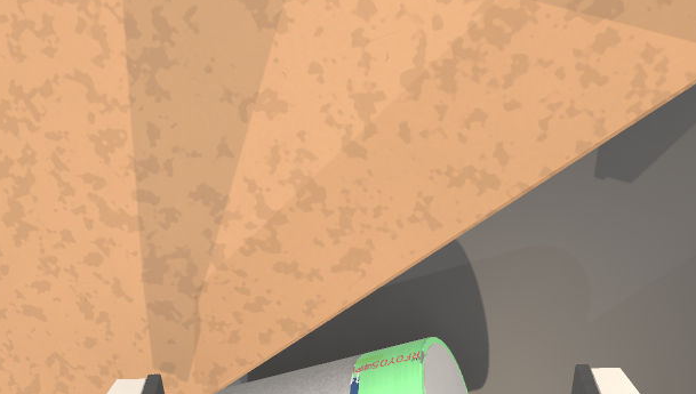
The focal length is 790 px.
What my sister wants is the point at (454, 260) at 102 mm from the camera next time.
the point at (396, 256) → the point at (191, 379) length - 51 mm
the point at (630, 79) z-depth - 112 mm
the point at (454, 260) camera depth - 186 mm
